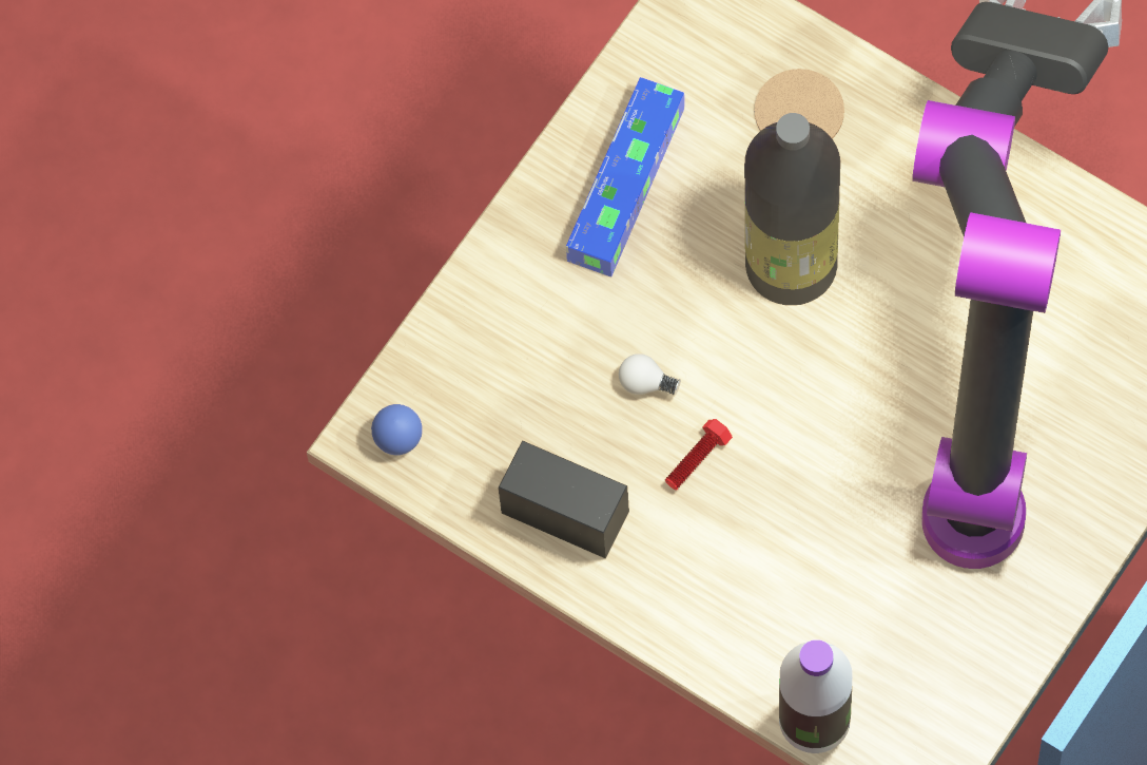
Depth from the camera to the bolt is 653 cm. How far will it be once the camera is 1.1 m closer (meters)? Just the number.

5.43

